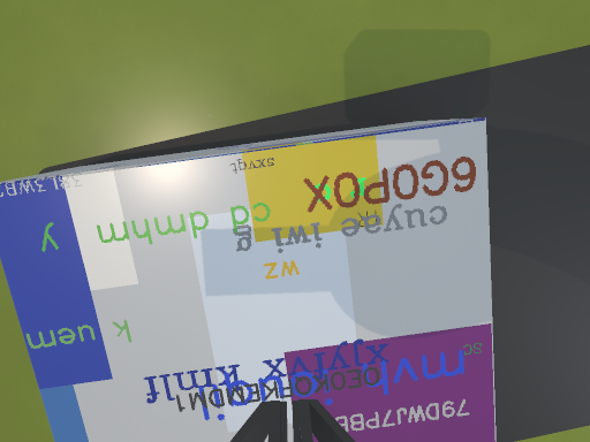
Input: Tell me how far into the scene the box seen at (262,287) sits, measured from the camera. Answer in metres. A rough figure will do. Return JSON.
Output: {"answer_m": 0.14}
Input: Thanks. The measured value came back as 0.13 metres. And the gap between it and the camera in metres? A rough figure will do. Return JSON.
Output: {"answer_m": 0.13}
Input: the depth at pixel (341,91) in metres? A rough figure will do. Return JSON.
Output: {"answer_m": 0.18}
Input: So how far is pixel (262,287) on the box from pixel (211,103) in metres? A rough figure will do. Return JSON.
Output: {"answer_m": 0.09}
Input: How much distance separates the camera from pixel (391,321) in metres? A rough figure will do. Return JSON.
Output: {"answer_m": 0.13}
